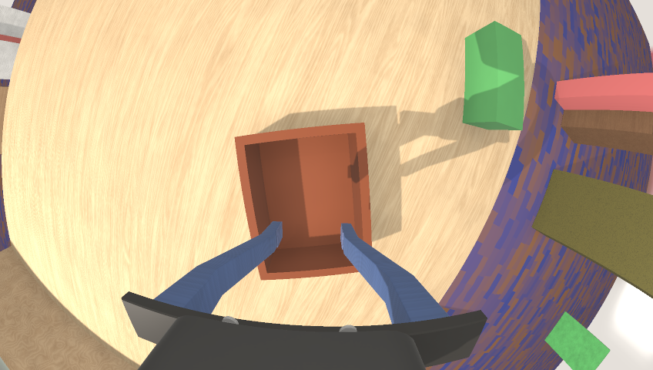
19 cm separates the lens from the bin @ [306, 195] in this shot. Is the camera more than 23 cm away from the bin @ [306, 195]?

no

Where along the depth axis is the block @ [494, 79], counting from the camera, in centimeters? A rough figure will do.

about 14 cm

